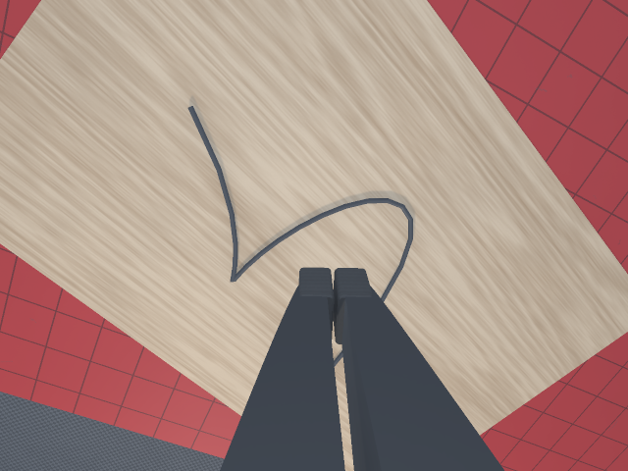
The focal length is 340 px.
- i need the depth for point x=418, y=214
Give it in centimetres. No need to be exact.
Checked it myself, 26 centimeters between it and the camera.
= 26
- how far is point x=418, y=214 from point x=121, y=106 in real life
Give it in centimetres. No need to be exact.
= 22
